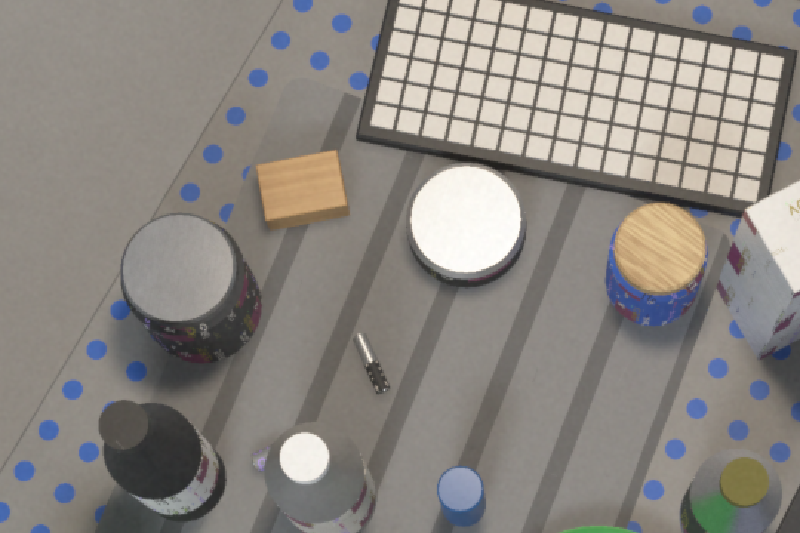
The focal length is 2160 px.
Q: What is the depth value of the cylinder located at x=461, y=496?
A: approximately 1.43 meters
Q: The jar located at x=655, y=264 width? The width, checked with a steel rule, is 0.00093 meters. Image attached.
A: 0.00093 meters can't be right. It looks like about 0.06 meters.
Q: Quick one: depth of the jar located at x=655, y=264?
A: approximately 1.44 meters
